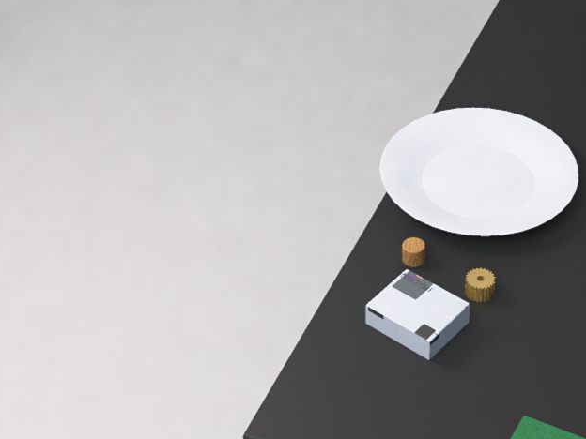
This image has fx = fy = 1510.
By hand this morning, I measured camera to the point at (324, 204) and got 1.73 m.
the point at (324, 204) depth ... 1.73 m
